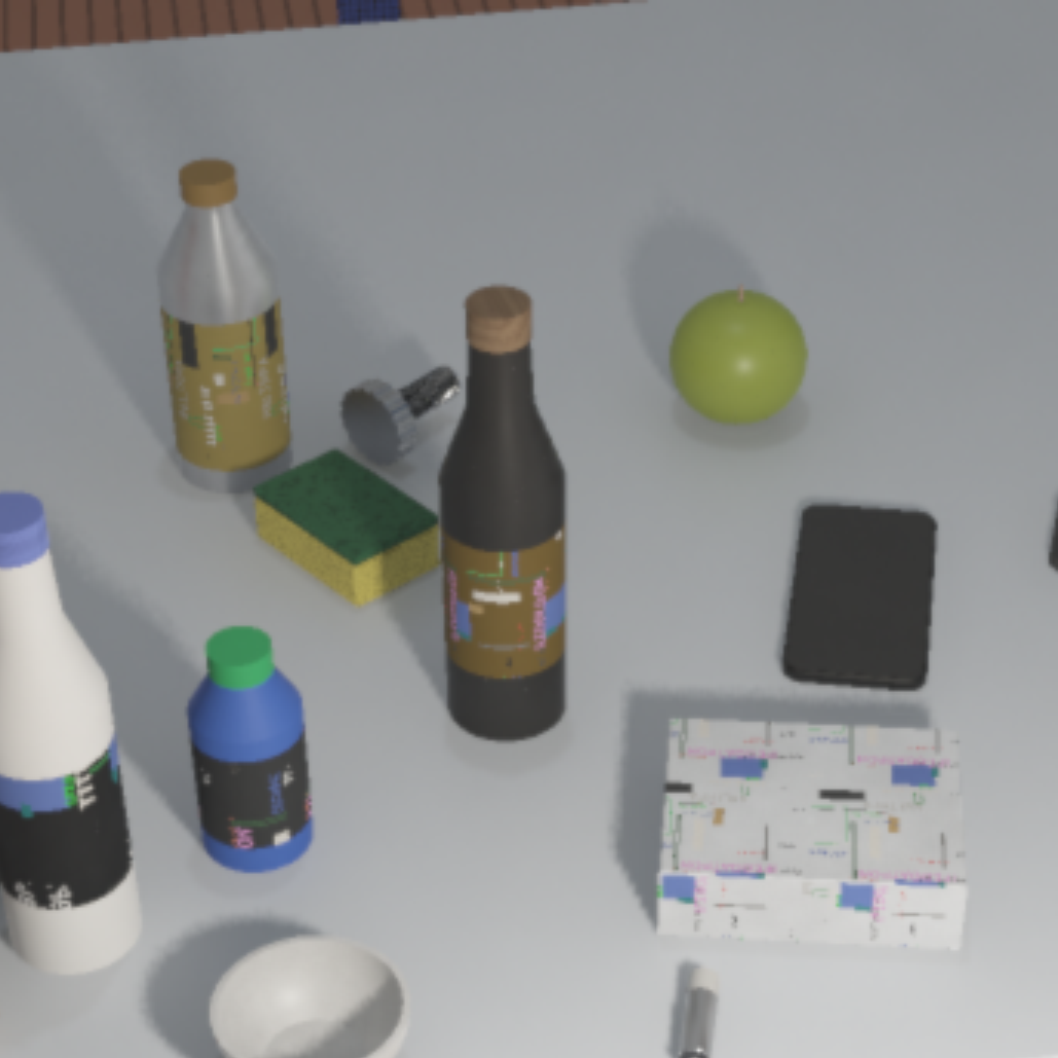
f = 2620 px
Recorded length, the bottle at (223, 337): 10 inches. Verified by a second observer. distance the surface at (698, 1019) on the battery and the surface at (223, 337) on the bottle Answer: ~26.5 inches
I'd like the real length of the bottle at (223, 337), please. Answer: 10 inches
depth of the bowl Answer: ~61.5 inches
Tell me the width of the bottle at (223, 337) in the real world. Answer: ~3.3 inches
